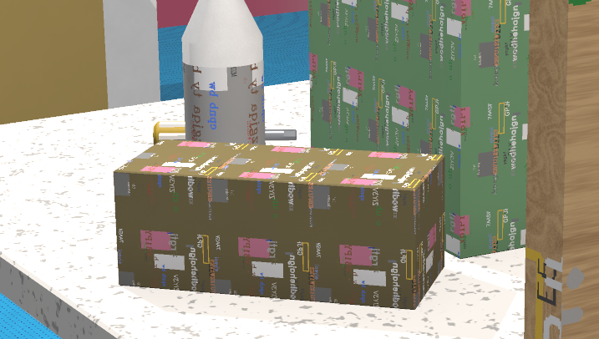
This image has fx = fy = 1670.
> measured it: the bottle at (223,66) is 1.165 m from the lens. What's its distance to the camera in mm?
1165 millimeters
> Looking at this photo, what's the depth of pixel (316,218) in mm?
~969 millimeters
